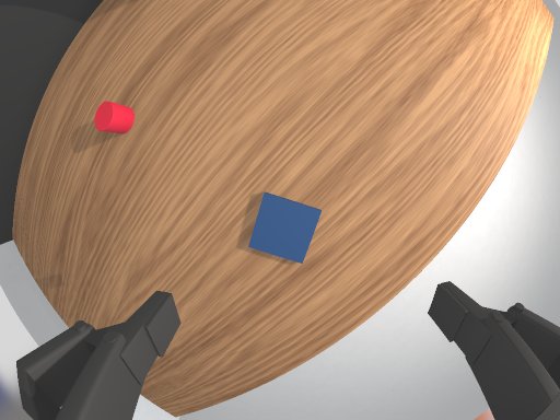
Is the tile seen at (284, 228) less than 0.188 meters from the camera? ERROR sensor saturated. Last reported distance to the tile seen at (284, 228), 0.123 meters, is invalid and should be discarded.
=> no
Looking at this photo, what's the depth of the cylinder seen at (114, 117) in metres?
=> about 0.204 meters
